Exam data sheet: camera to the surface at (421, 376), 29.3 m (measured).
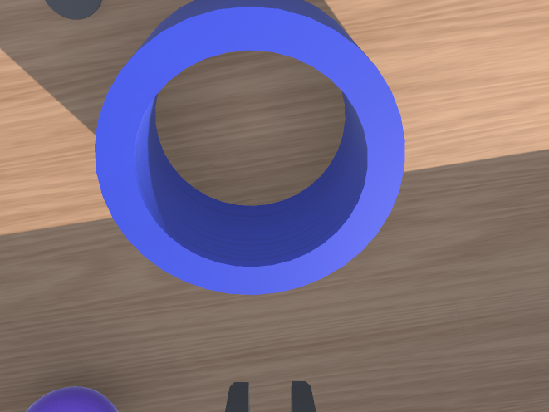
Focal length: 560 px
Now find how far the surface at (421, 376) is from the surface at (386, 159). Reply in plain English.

About 15.7 centimetres.

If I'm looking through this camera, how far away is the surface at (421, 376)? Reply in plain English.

29.3 m can't be right. It looks like about 29.3 centimetres.

